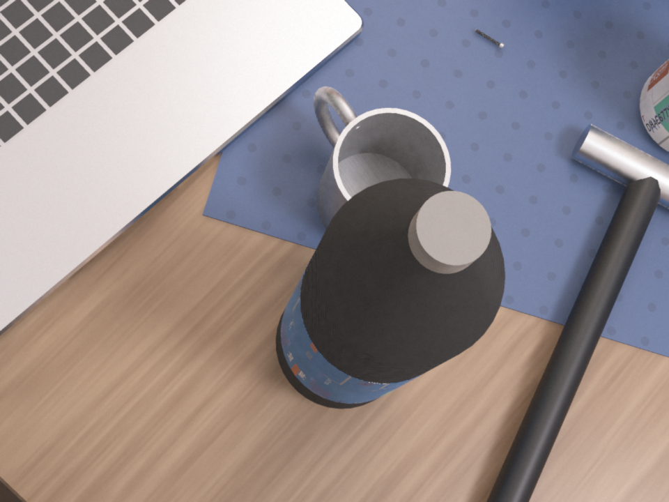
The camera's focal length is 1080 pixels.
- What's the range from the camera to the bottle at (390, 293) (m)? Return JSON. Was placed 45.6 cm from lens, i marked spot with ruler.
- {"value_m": 0.456}
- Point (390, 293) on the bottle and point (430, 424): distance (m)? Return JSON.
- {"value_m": 0.281}
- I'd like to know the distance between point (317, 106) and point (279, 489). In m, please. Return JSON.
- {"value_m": 0.25}
